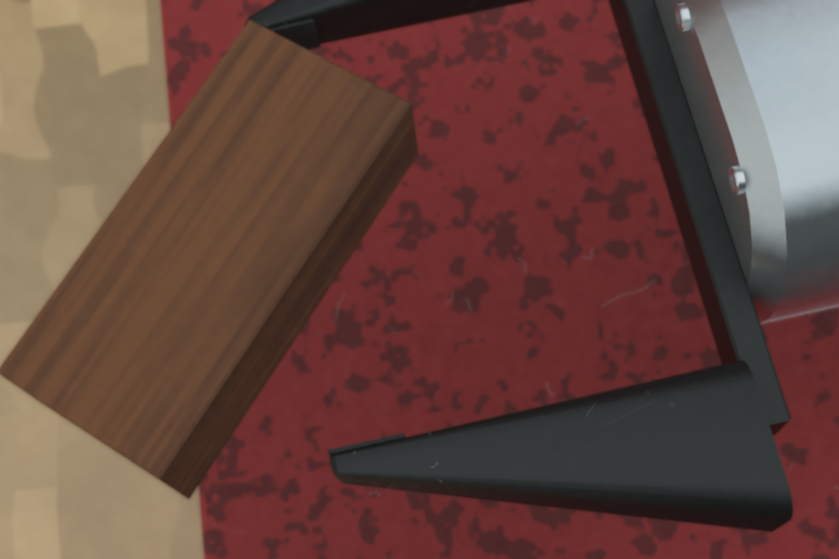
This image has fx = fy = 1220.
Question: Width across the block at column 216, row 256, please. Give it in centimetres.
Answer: ~4.4 cm

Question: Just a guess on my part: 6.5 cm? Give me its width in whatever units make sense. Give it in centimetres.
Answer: ~4.4 cm

